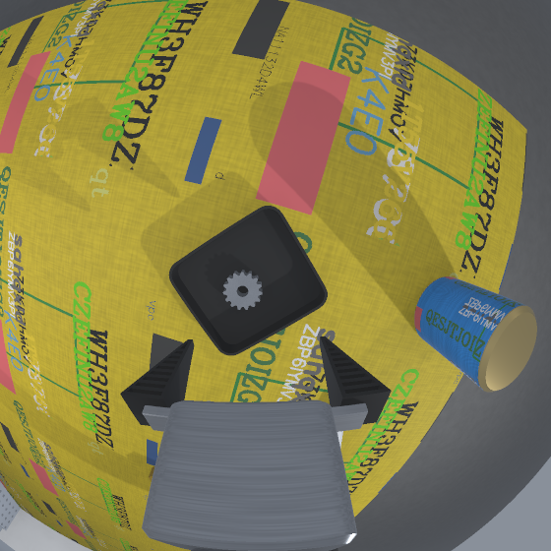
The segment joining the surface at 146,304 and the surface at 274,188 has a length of 15.8 centimeters.
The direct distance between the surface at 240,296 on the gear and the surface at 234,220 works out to 6.4 centimeters.
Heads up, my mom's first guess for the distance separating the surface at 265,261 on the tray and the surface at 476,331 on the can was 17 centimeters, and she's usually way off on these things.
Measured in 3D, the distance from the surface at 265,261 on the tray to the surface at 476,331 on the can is 17.9 centimeters.
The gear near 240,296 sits 21.6 centimeters from the camera.
